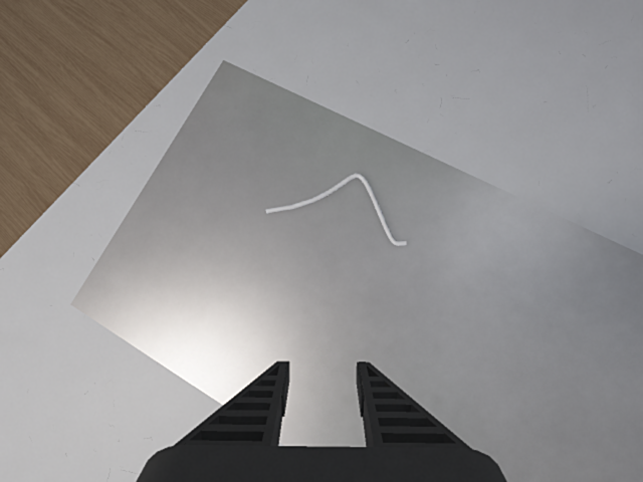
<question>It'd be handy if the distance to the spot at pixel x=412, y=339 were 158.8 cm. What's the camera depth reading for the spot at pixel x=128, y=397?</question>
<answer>~40.5 cm</answer>
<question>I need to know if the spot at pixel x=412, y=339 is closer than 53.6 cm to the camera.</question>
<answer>yes</answer>
